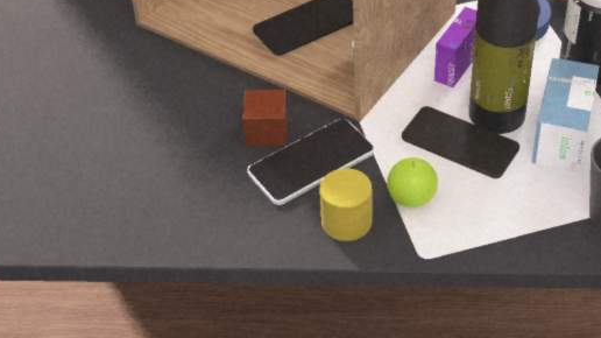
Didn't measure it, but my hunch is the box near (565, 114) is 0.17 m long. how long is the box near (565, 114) 0.14 m.
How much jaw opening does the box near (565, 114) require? 0.06 m.
